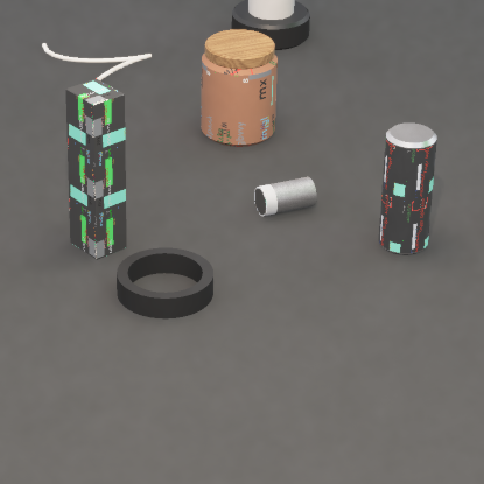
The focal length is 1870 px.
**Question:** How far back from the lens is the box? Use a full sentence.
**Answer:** The z-distance from the camera to the box is 190 centimetres.

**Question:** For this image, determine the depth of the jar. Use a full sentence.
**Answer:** Along the camera's viewing axis, the jar is 214 centimetres out.

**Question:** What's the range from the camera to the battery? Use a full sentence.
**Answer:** The scene depth at the battery is 203 centimetres.

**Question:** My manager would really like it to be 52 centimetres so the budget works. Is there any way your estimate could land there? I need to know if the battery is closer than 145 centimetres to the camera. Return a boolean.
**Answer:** false

